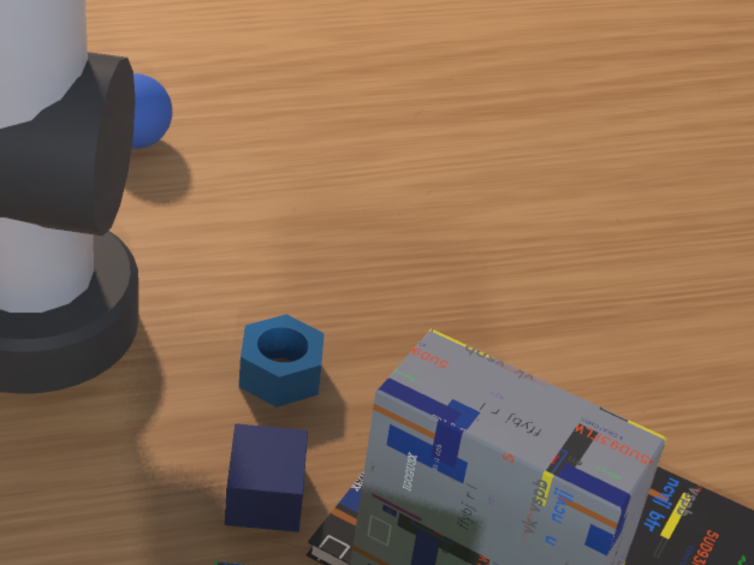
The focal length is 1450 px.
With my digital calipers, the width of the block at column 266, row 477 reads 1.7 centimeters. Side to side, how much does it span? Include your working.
Real size = 1.7 cm, as given
No estimate is needed, so the answer is 1.7 cm.
